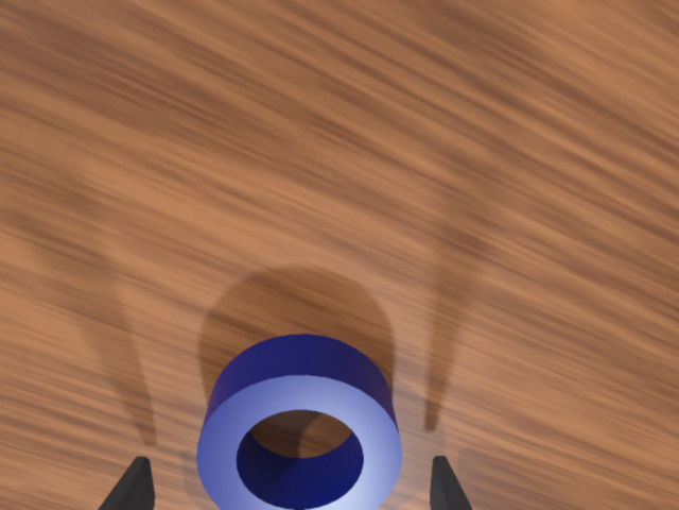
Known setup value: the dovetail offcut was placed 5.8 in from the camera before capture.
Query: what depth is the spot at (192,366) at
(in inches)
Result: about 5.9 in
